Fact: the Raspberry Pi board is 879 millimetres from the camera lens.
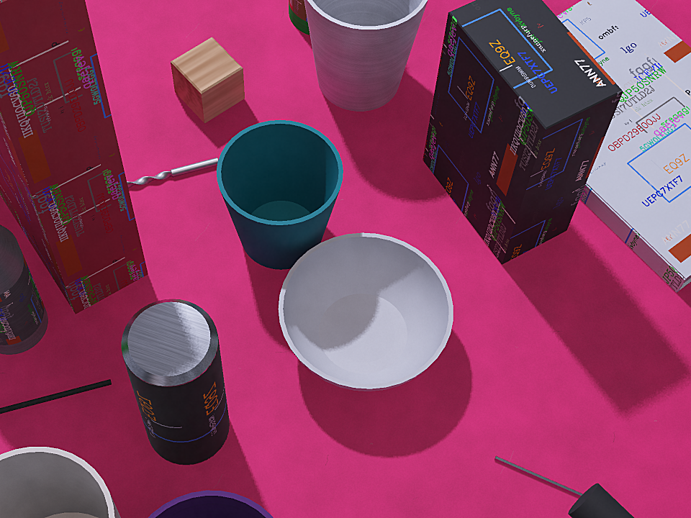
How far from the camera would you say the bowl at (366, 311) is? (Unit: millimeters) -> 775 millimetres
